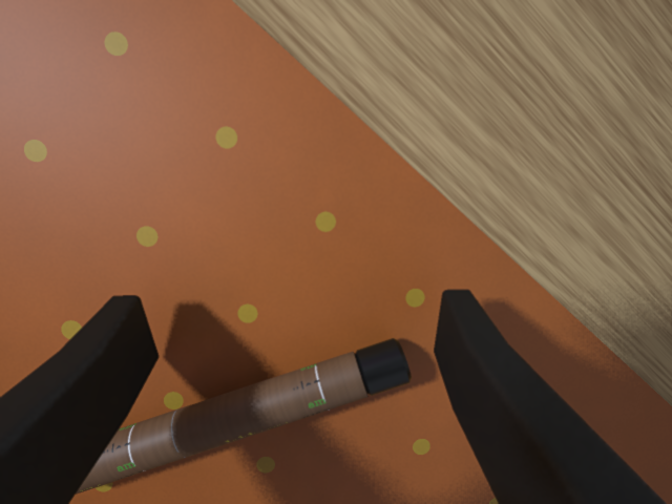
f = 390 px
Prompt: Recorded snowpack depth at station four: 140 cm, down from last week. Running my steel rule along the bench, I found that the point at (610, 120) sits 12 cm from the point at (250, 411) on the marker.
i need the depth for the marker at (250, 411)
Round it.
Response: roughly 10 cm

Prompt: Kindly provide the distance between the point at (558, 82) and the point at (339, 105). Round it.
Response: roughly 6 cm

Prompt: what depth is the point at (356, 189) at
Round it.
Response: roughly 10 cm

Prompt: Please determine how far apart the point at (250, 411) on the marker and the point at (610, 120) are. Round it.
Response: 12 cm

